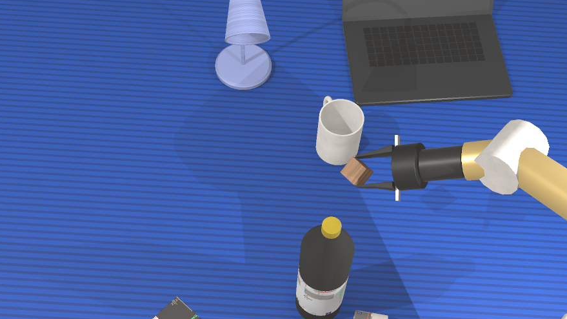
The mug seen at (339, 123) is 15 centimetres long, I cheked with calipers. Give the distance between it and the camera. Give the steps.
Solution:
Real size ≈ 15.0 cm (from the question)
Endpoints: (332, 164), (345, 99)
Size in the image = √((345 - 332)² + (164 - 99)²) = 66 px
Focal length ≈ 730 px
Depth = focal length × real size / size in the image = 730 × 15.0 / 66 = 165.9 cm
